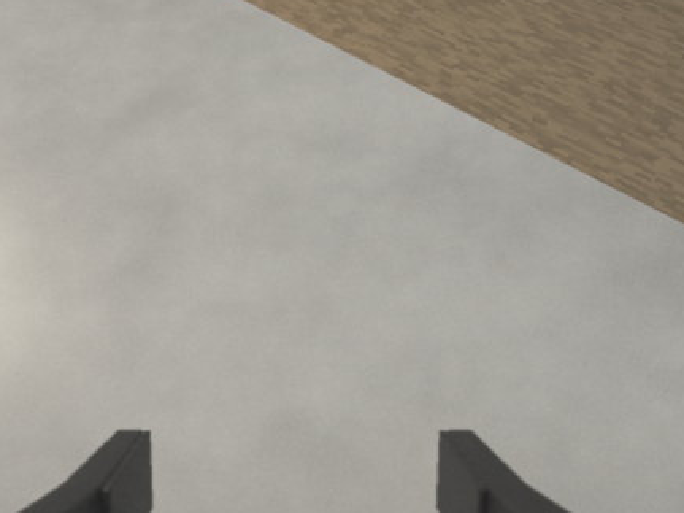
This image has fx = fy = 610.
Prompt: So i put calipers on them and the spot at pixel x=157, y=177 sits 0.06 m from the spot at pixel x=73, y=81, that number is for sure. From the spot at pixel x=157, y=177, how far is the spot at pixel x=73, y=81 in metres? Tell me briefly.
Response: From what you told me, 0.06 metres.

